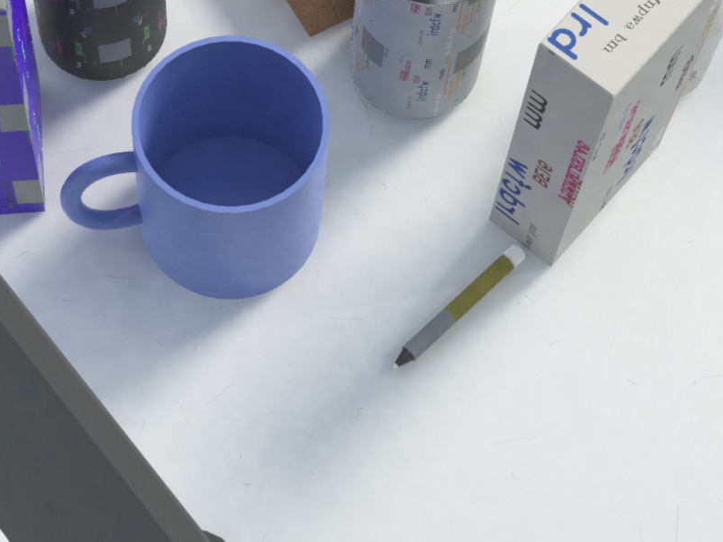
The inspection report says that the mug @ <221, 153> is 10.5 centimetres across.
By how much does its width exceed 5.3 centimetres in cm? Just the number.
5.2
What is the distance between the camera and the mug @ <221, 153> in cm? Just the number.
102.5
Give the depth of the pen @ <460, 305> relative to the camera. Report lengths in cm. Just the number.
98.2
